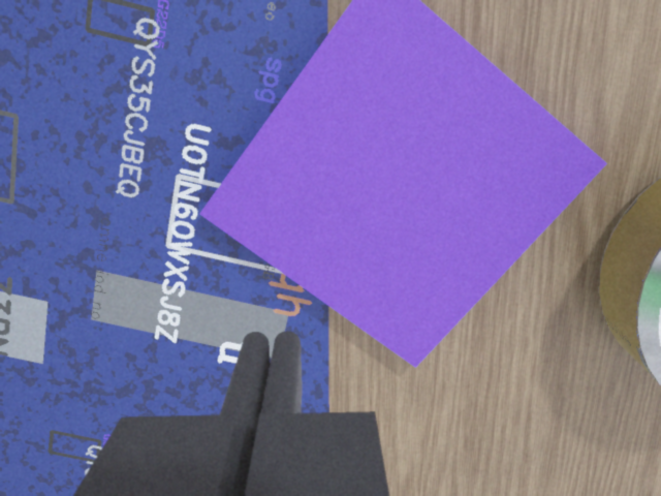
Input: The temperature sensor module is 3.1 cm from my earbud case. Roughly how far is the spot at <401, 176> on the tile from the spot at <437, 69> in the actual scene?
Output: Somewhere around 3.4 cm.
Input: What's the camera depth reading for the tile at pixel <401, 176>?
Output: About 17.9 cm.
